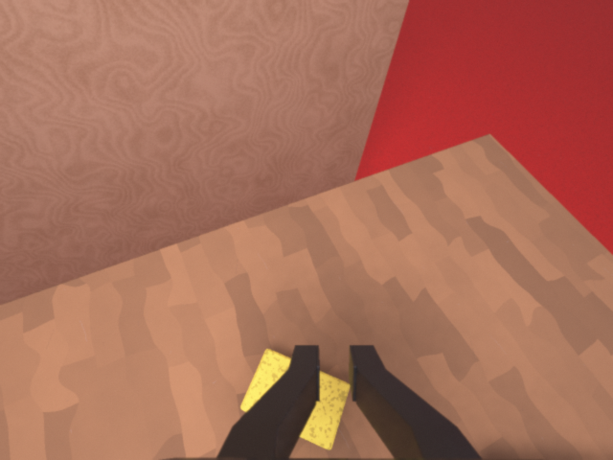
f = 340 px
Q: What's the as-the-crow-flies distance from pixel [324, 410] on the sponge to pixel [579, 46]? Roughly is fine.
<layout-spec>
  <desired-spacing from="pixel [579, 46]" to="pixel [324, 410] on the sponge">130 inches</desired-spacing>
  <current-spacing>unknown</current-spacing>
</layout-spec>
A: 105 inches.
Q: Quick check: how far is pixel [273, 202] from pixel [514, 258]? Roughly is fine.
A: 26 inches.
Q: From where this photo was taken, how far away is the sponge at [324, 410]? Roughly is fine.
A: 12 inches.
